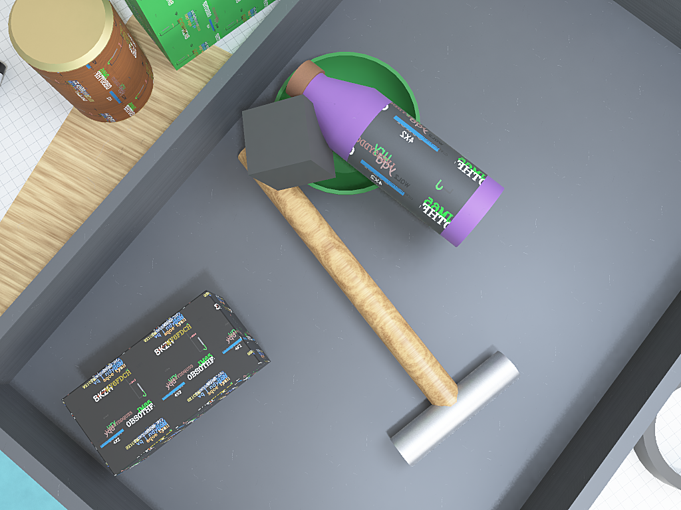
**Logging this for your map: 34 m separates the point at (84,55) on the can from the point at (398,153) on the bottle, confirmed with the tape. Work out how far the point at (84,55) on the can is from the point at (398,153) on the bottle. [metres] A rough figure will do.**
I think there's been a mix-up: it looks like 0.23 m, not 34 m.

